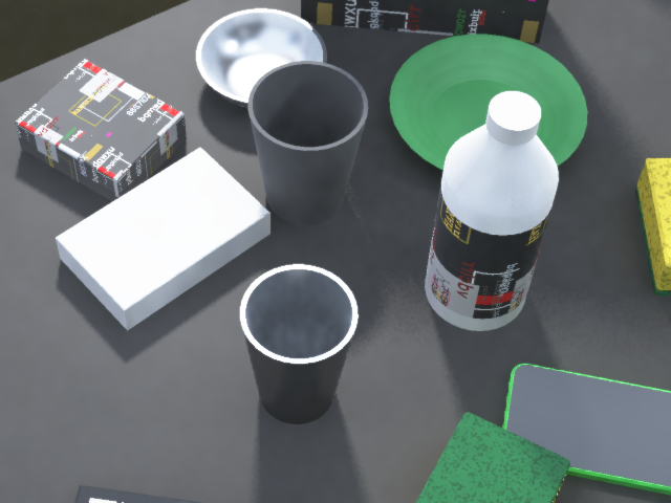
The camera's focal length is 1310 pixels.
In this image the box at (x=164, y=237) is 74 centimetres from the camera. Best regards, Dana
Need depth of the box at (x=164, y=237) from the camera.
74 centimetres.
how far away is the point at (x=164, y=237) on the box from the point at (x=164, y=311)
4.2 centimetres.
